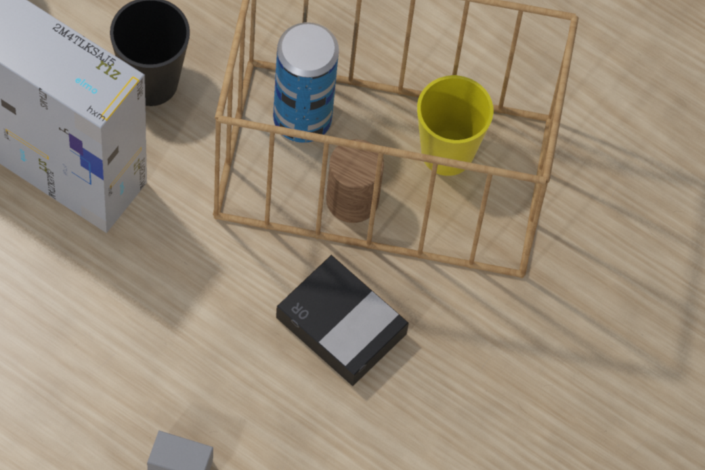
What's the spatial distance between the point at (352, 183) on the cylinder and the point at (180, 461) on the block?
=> approx. 0.28 m
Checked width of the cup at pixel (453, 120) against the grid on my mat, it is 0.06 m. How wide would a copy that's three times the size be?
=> 0.18 m
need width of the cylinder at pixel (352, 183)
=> approx. 0.04 m
